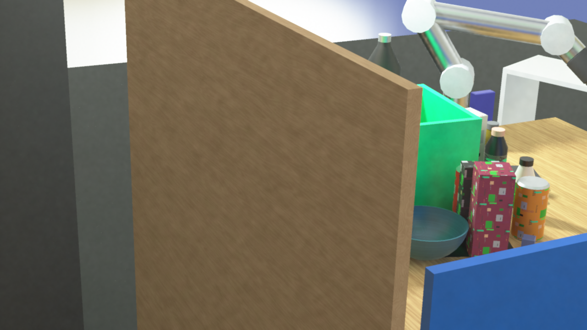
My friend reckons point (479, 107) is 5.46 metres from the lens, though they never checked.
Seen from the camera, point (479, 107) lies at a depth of 5 metres.
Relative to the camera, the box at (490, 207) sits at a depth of 1.84 metres.
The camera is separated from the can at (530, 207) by 1.94 metres.
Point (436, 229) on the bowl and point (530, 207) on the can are 0.19 metres apart.
